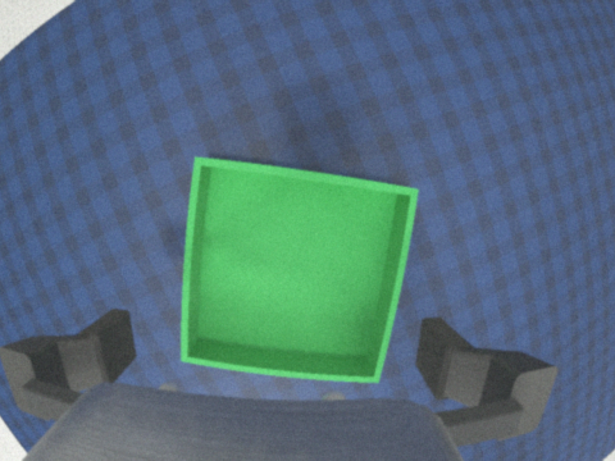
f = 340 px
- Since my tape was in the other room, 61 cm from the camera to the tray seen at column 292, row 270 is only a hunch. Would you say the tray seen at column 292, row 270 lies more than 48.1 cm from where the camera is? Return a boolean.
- false
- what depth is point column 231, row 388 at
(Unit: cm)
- about 22.7 cm
